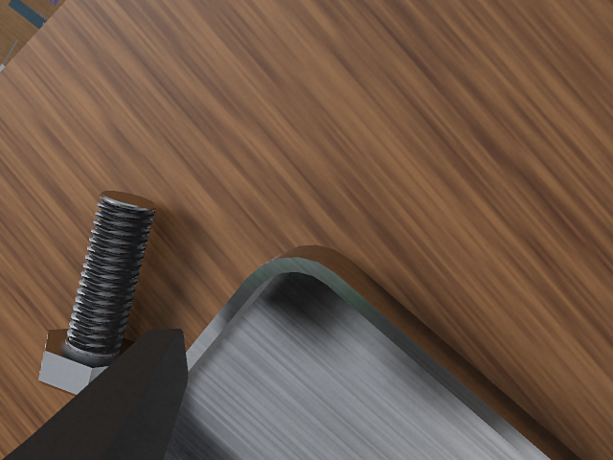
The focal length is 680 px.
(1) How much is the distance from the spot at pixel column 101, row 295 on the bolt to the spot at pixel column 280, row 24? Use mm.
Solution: roughly 68 mm
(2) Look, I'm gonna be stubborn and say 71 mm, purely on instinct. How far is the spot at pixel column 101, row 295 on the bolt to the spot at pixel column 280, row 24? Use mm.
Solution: roughly 68 mm
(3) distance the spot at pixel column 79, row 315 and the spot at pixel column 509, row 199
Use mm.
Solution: roughly 93 mm
